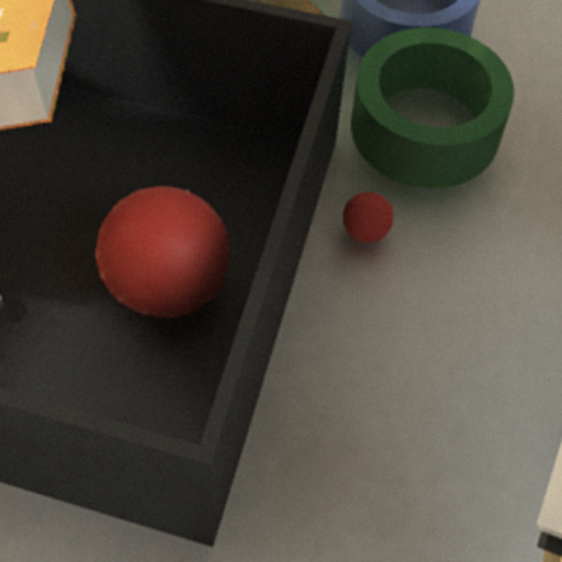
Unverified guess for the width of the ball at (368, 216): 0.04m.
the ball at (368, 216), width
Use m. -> Roughly 0.03m.
